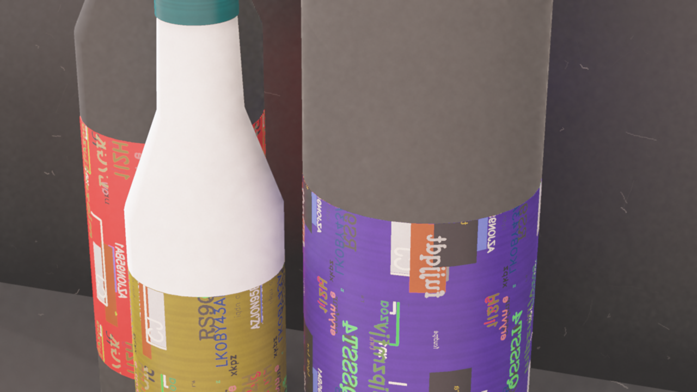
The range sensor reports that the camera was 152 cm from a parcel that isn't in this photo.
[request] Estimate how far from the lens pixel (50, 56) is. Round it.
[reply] 74 cm
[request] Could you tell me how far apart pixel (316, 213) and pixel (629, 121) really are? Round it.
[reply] 19 cm
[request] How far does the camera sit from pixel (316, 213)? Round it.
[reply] 55 cm
